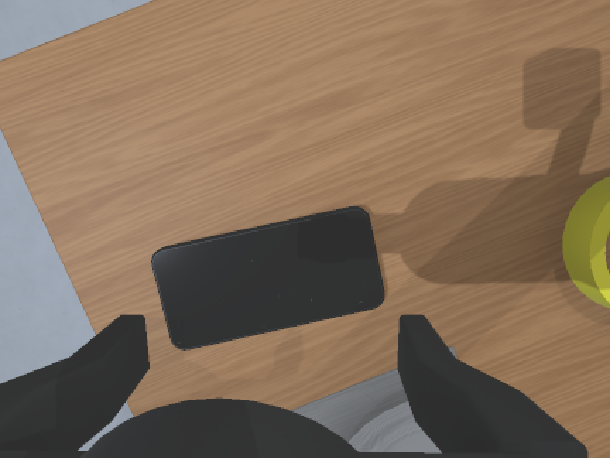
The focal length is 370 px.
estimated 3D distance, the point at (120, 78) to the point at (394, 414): 0.274 m.
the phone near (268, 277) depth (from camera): 0.242 m.
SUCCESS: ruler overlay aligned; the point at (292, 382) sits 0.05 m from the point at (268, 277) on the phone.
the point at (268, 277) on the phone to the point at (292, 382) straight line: 0.05 m.
